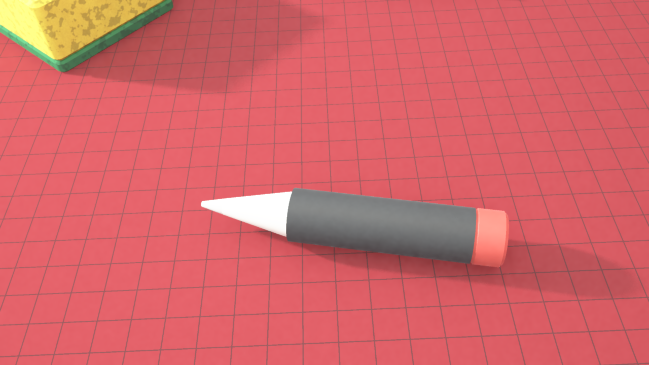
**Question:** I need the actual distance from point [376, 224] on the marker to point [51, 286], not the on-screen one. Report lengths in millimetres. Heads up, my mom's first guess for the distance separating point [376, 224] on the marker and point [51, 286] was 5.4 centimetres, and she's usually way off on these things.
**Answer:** Roughly 111 mm.

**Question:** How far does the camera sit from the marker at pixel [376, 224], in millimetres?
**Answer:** 201 mm, roughly.

